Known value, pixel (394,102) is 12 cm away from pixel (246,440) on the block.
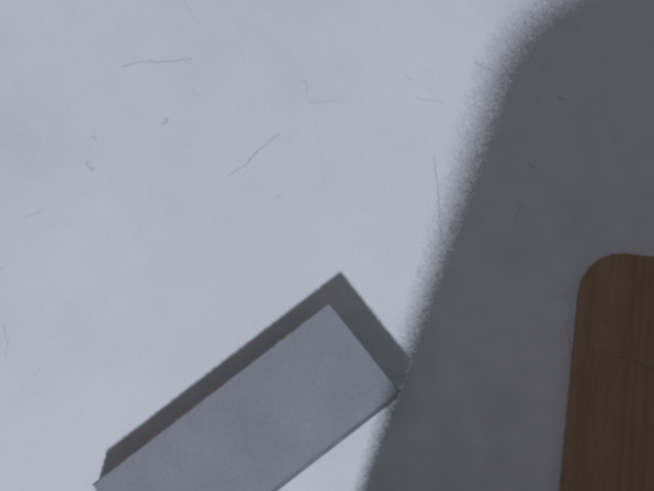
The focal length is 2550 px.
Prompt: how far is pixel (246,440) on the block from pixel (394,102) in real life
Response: 12 cm

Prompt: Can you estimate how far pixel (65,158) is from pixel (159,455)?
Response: 10.2 cm

